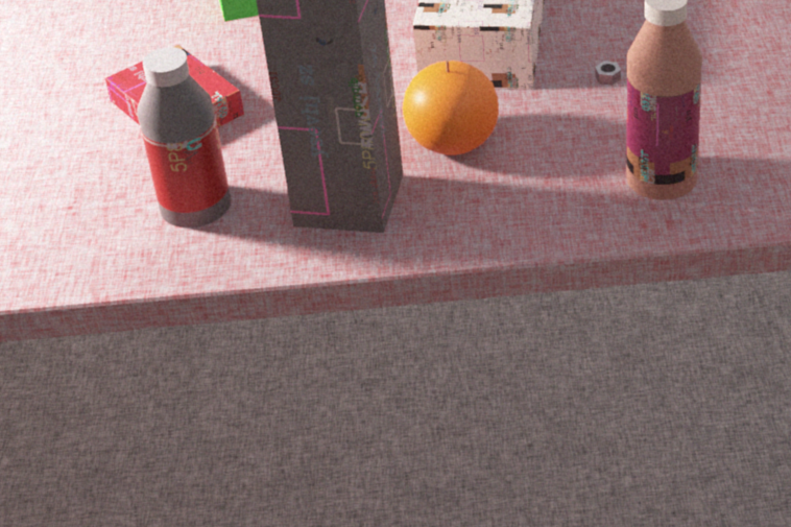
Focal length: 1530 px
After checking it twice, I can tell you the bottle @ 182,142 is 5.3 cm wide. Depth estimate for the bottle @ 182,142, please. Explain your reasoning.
True size = 5.3 cm (given)
Endpoints: (144, 145), (217, 129)
Size in pixels = sqrt((217 - 144)^2 + (145 - 129)^2) = 75 px
Depth = focal length * true size / size in pixels = 1530 * 5.3 / 75 = 108.1 cm
